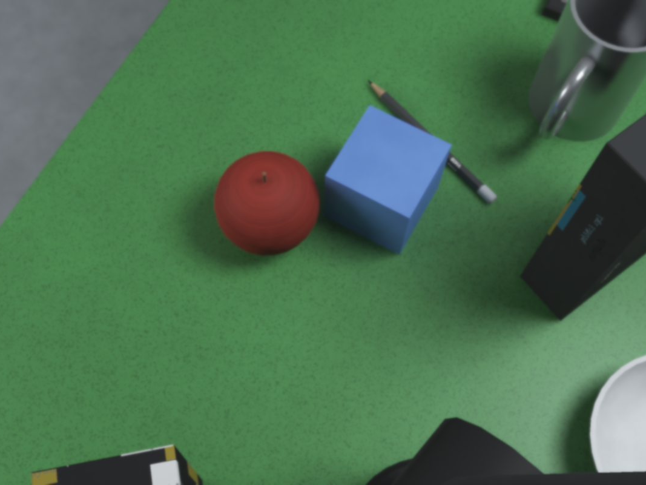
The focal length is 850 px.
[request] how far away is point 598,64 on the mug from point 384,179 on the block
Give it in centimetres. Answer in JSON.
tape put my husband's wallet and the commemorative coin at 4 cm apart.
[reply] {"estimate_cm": 16}
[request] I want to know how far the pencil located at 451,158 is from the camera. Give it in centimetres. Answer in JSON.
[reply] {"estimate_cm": 62}
